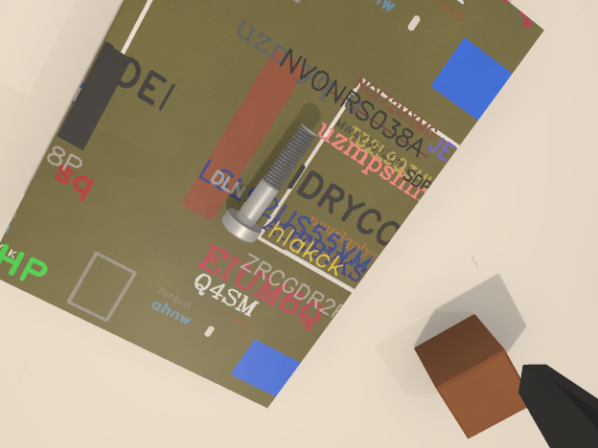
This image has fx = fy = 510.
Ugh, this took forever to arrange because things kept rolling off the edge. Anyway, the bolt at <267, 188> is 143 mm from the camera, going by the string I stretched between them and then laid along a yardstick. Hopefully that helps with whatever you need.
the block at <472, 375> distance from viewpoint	180 mm
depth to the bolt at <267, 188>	143 mm
